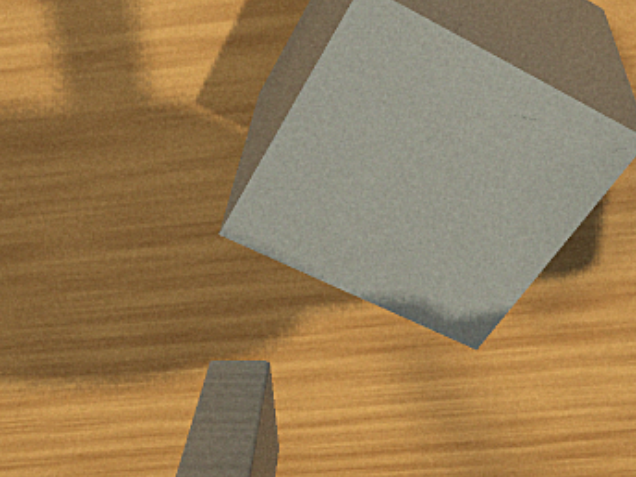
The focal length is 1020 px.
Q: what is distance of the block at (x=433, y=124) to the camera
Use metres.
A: 0.142
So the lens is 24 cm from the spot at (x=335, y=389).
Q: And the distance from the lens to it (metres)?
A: 0.24
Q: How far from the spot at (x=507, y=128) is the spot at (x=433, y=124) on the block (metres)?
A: 0.011
